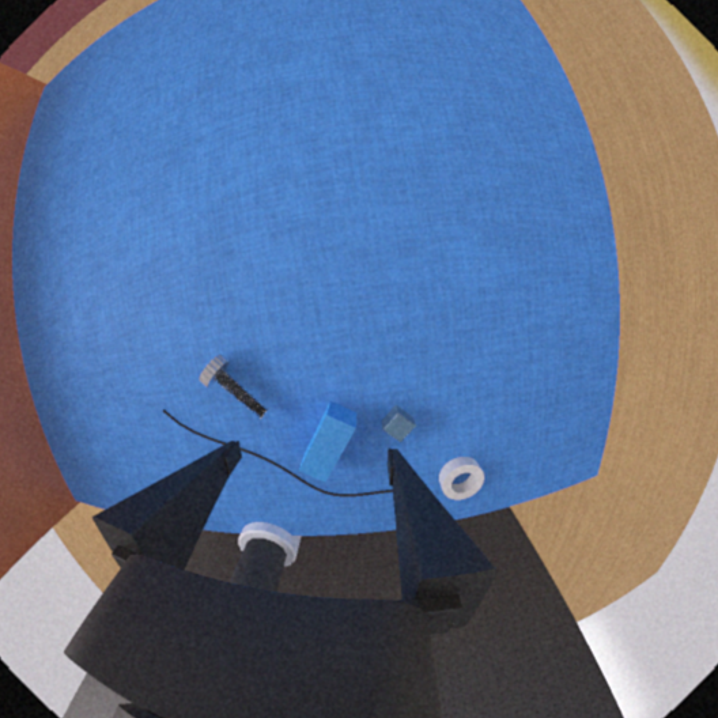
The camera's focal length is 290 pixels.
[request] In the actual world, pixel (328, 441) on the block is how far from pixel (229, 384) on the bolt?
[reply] The distance is about 0.121 metres.
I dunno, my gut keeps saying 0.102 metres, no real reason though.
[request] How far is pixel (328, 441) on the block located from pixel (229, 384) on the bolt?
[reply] Looks like 0.121 metres.
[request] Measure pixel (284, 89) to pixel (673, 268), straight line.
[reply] They're about 2.451 metres apart.
